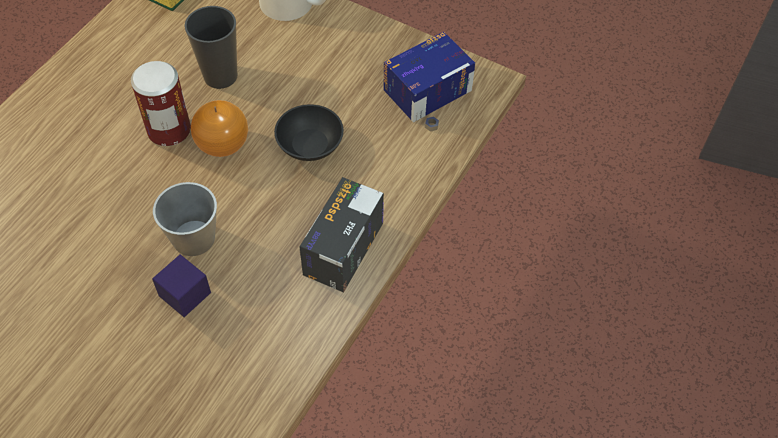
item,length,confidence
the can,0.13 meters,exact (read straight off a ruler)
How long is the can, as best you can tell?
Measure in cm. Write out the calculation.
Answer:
True span = 13.0 cm (as stated)
No estimate is needed, so the answer is 13.0 cm.
